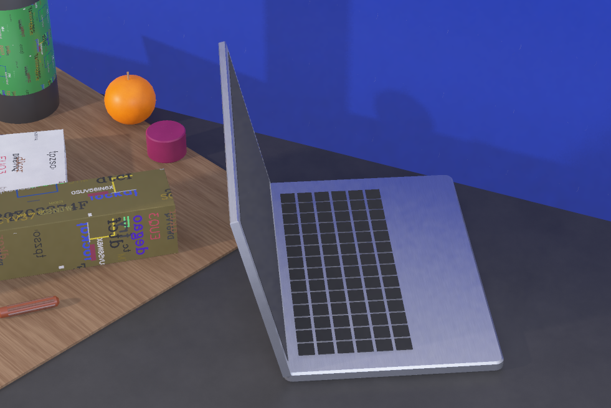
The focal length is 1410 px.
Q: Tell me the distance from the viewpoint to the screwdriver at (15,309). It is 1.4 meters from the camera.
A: 1.4 meters
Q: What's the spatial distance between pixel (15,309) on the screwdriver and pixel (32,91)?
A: 0.36 meters
